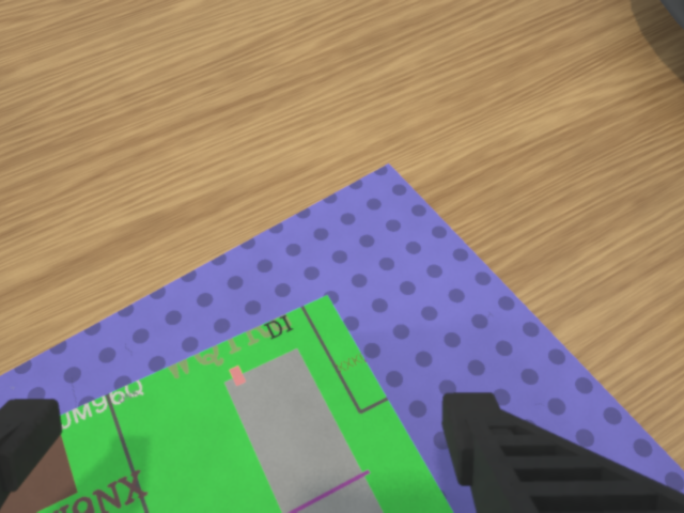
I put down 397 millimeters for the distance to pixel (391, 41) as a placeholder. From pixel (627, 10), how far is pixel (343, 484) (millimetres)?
roughly 258 millimeters
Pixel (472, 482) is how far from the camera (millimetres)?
roughly 107 millimeters
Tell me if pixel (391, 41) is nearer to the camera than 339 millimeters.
yes
